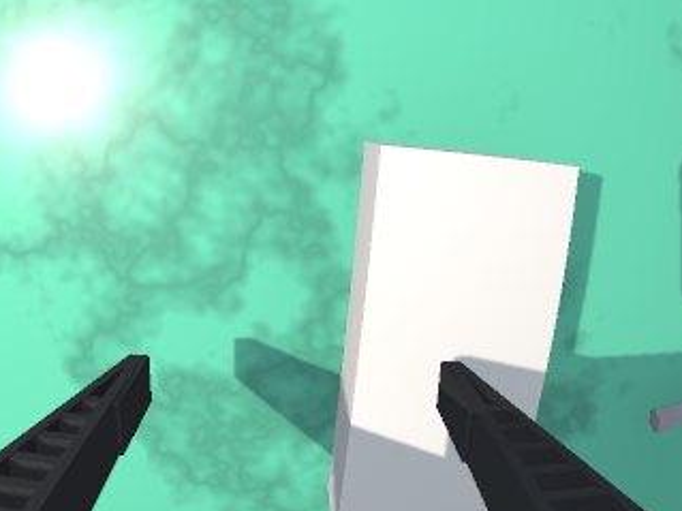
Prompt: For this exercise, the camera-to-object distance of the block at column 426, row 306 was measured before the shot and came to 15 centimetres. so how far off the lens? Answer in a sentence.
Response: In camera coordinates, the block at column 426, row 306 has a depth of 15 centimetres.

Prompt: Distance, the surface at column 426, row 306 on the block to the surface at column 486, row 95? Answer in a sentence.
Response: Between the surface at column 426, row 306 on the block and the surface at column 486, row 95, the distance is 6.7 centimetres.

